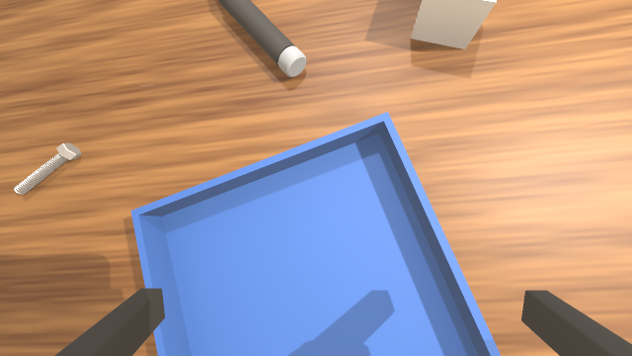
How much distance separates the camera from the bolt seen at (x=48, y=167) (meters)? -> The bolt seen at (x=48, y=167) sits 0.156 metres from the camera.
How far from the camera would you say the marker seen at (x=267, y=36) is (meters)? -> Seen from the camera, the marker seen at (x=267, y=36) lies at a depth of 0.146 metres.
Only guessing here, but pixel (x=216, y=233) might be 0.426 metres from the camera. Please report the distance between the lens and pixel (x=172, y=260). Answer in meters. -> The camera sees pixel (x=172, y=260) at a depth of 0.139 metres.
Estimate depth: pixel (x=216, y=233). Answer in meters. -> Seen from the camera, pixel (x=216, y=233) lies at a depth of 0.139 metres.
